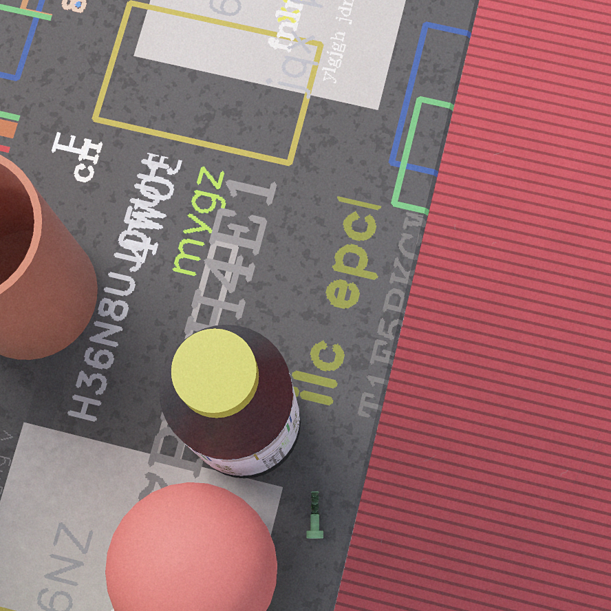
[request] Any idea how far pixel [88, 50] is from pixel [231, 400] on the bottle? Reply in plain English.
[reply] Somewhere around 25.6 centimeters.
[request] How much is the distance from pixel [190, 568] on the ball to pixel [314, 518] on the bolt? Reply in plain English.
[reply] I get 8.4 centimeters.
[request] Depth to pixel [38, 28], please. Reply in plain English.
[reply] It's 61.8 centimeters away.
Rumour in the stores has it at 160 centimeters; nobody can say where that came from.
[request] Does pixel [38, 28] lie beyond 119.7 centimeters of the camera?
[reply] No
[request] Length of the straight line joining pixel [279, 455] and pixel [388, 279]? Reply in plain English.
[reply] I'd say 10.5 centimeters.
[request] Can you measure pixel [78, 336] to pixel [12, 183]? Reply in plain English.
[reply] Looks like 9.6 centimeters.
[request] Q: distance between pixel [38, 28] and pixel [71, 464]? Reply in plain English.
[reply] It comes to 21.9 centimeters.
